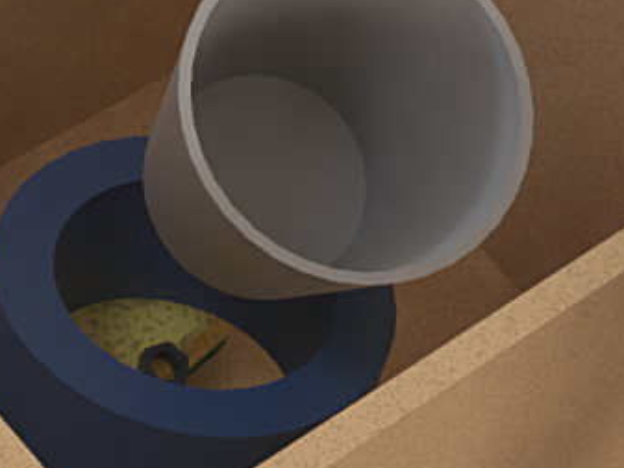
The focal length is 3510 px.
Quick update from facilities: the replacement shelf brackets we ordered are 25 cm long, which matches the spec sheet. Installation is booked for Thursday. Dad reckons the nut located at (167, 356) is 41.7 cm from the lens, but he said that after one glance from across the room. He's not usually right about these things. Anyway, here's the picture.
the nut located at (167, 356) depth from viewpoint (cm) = 96.8
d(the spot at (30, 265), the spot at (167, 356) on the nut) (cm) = 7.2
